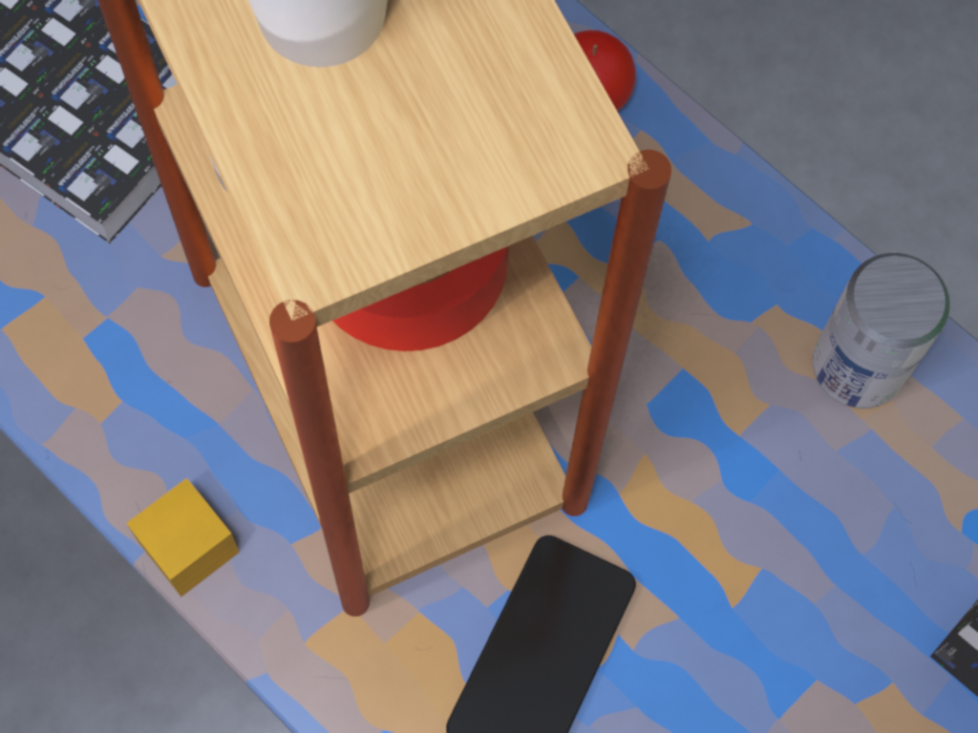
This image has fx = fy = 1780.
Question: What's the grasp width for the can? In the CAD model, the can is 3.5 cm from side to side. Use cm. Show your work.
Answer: Physical size ≈ 3.5 cm (from the question)
No estimate is needed, so the answer is 3.5 cm.
